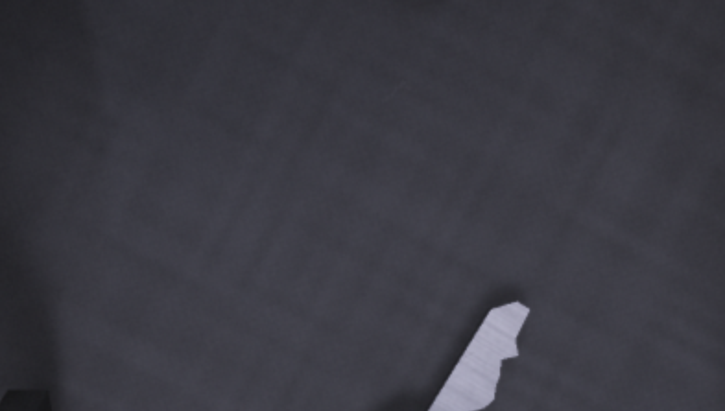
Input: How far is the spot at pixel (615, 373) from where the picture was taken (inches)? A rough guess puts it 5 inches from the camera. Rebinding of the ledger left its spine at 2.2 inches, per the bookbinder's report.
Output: Around 5.7 inches
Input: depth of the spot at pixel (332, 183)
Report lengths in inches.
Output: Around 5.5 inches
